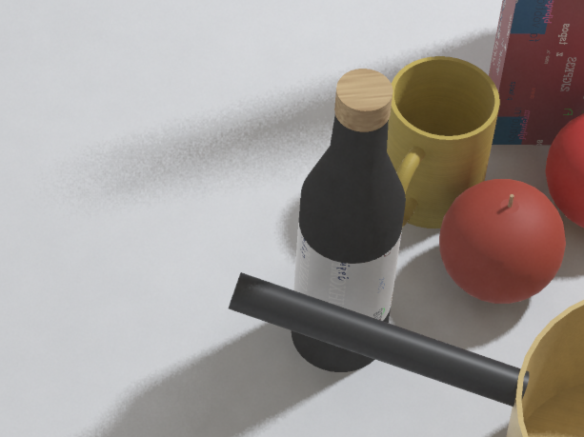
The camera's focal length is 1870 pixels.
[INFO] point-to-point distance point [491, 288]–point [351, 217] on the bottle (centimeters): 15.1
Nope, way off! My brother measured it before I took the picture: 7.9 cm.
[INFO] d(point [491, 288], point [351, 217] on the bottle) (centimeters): 7.9
